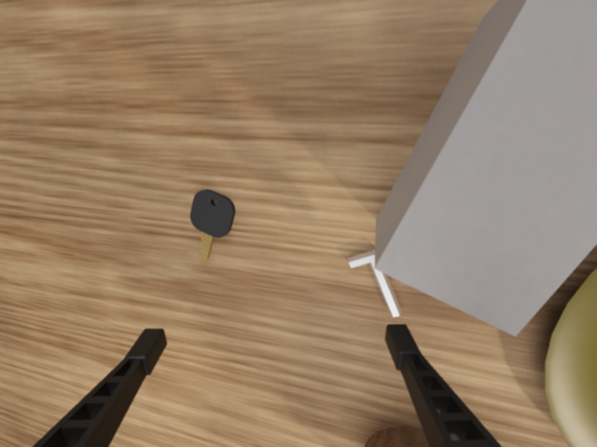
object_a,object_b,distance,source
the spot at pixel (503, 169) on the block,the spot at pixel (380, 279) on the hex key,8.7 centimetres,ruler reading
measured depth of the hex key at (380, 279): 15 centimetres
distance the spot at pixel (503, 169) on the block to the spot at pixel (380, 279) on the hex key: 8.7 centimetres
